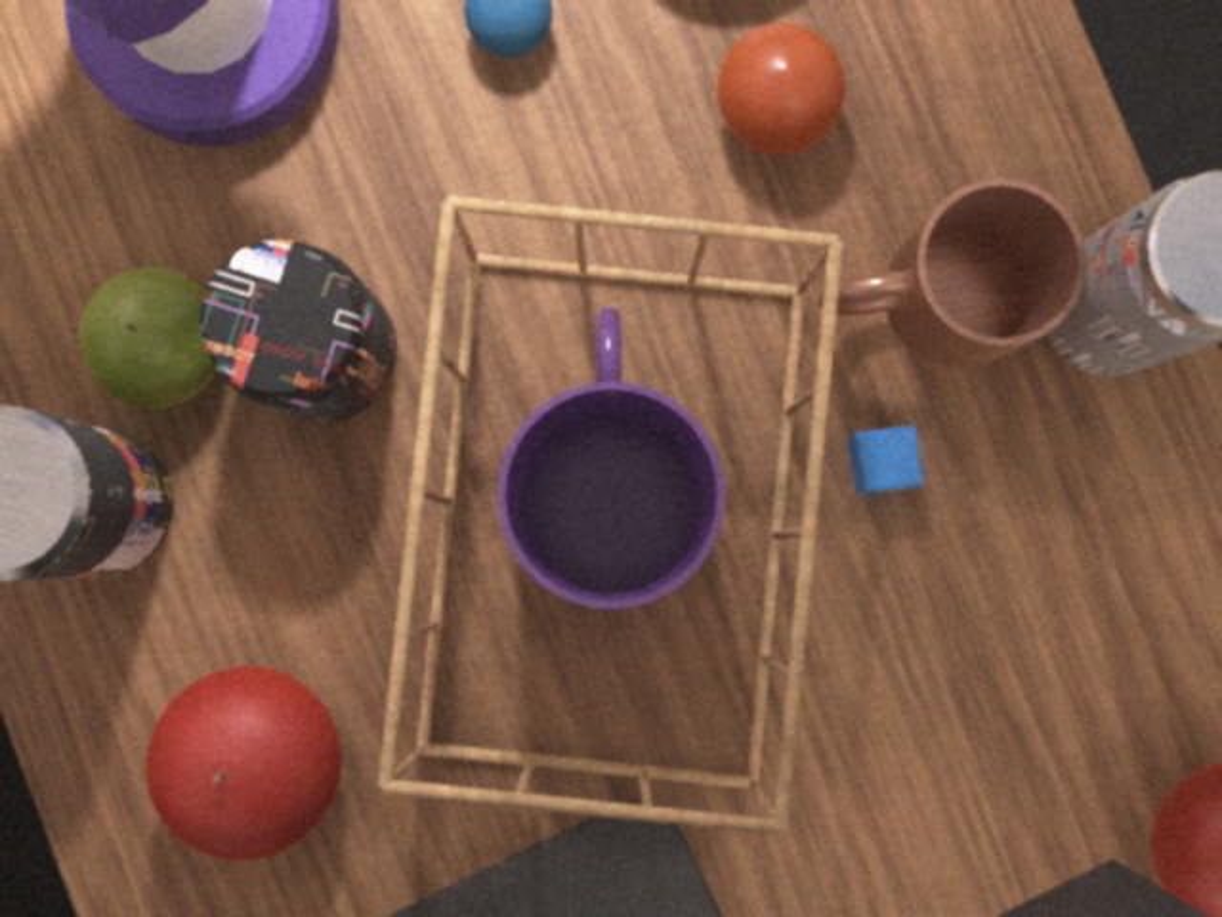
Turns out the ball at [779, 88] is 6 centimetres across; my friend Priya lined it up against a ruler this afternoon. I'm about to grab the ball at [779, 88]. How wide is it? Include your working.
Actual size = 6.0 cm (as stated)
So the width is 6.0 cm.
